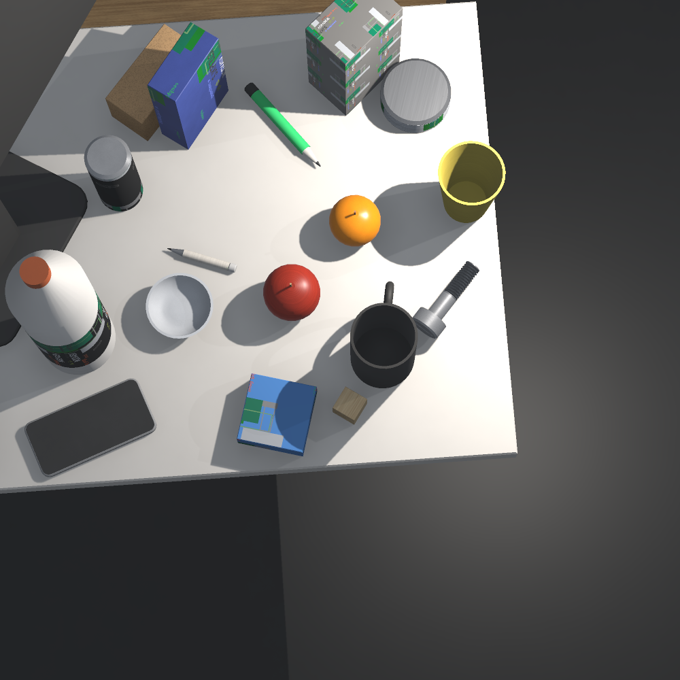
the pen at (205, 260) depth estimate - 219 cm
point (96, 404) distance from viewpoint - 216 cm
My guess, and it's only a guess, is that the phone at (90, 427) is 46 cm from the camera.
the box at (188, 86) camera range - 208 cm
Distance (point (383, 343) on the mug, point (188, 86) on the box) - 38 cm
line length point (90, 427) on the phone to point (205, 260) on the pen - 24 cm
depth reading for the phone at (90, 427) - 215 cm
